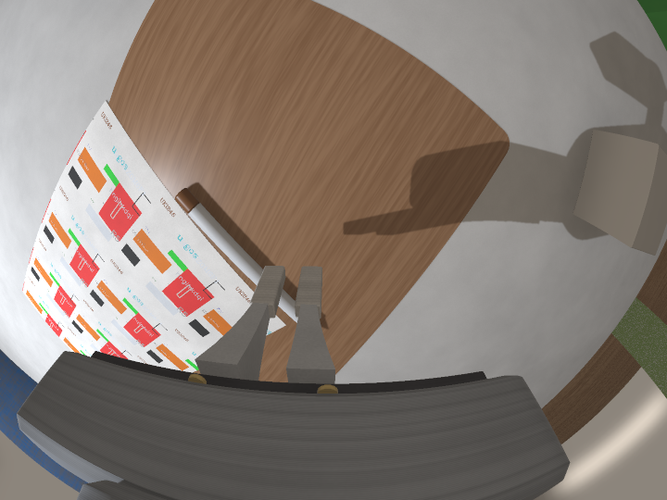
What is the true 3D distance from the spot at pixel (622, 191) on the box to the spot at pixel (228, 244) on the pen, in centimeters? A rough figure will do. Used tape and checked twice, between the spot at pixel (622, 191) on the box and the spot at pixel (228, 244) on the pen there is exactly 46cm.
46cm
